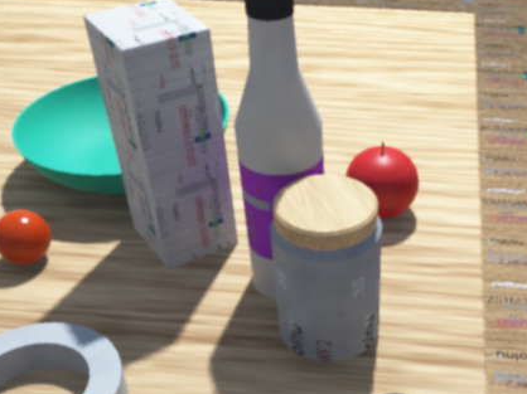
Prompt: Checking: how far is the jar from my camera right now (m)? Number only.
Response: 0.468

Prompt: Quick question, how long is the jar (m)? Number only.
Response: 0.127

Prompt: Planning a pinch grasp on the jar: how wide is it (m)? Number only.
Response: 0.069

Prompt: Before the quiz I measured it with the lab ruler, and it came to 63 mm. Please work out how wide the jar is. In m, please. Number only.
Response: 0.063

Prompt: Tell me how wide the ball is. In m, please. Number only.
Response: 0.037

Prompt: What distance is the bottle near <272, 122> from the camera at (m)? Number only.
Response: 0.441

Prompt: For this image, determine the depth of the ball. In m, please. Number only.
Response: 0.529

